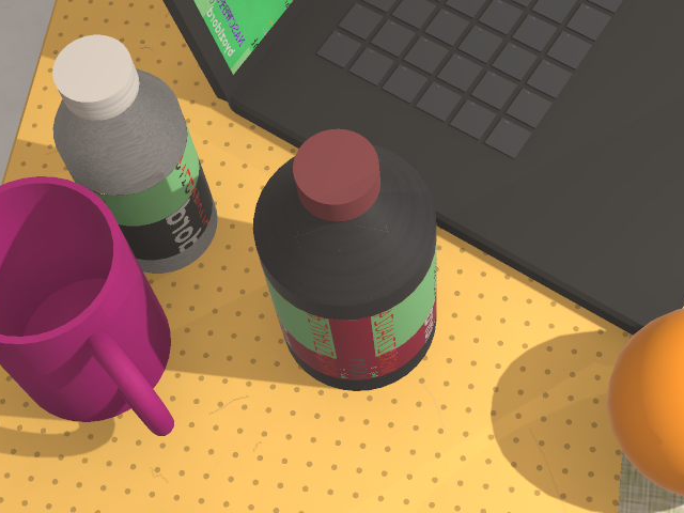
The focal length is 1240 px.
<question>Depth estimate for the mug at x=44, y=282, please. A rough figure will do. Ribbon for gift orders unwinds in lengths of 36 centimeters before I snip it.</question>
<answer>56 centimeters</answer>
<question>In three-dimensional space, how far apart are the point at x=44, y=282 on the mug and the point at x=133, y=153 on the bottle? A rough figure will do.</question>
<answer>10 centimeters</answer>
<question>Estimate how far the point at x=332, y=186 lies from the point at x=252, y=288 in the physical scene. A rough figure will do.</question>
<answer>15 centimeters</answer>
